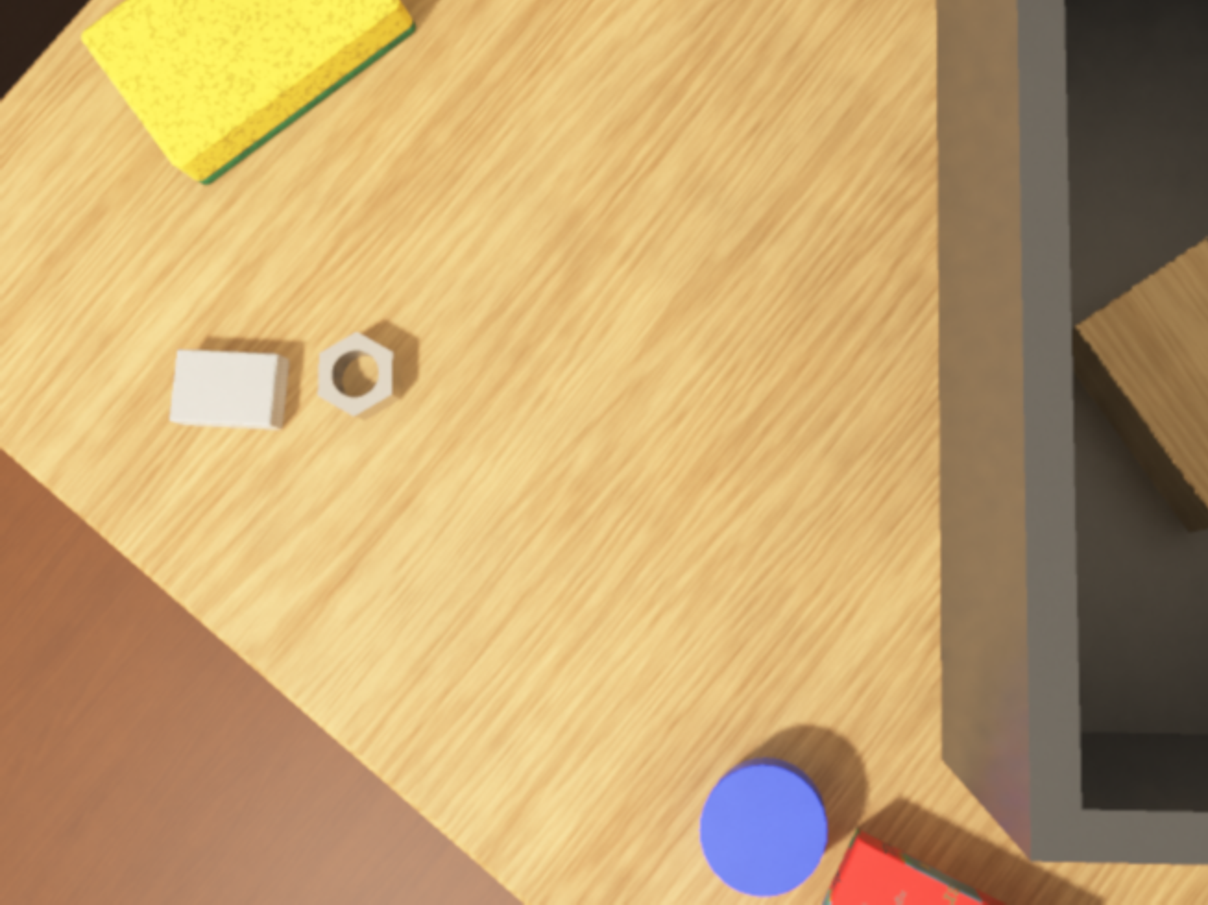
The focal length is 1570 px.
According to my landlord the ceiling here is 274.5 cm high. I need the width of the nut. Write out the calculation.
Depth ~ 54.8 cm
Edges: (320, 354), (400, 399)
Size in pixels = sqrt((400 - 320)**2 + (399 - 354)**2) = 92 px
True size = depth * size in pixels / focal length = 54.8 * 92 / 1570 = 3.2 cm
